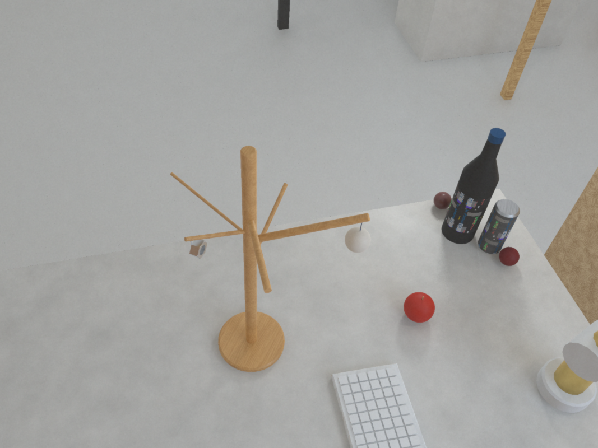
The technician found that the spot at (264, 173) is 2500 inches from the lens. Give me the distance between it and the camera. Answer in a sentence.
It looks closer to 94 inches, so I'd double-check that 2500 inches.
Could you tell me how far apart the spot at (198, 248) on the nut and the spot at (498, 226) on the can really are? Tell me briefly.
Somewhere around 28.1 inches.
